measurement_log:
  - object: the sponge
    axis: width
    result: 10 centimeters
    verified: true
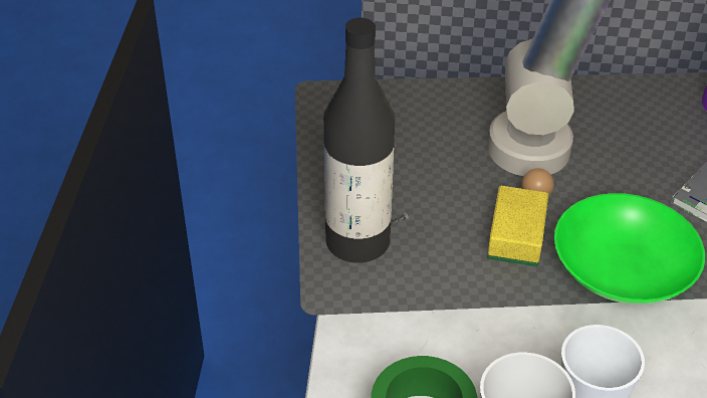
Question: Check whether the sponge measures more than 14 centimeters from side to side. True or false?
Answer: false

